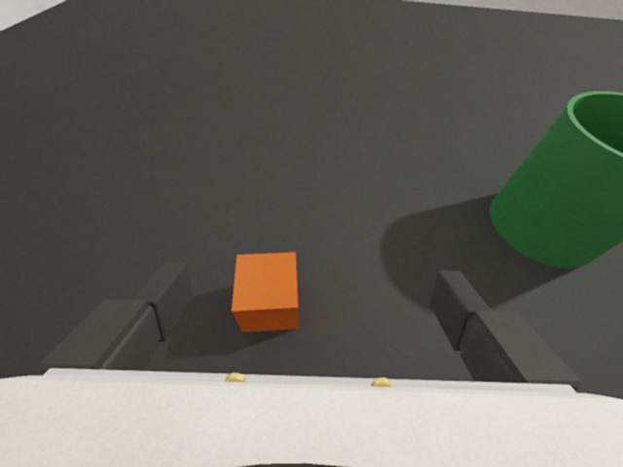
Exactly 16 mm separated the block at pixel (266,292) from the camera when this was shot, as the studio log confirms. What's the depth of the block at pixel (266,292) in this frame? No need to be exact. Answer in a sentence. Roughly 16 cm. The 16 mm figure must have the wrong number or unit.
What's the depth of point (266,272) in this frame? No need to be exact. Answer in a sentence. I'd say 16 cm.
